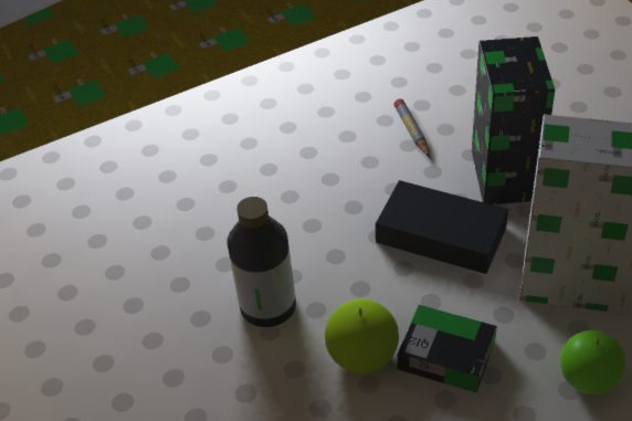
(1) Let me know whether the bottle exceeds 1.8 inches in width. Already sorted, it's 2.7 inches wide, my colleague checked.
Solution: yep
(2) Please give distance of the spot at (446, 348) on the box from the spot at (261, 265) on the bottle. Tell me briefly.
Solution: Straight line: 9.2 inches.
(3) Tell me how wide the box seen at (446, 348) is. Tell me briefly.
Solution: 3.9 inches wide.
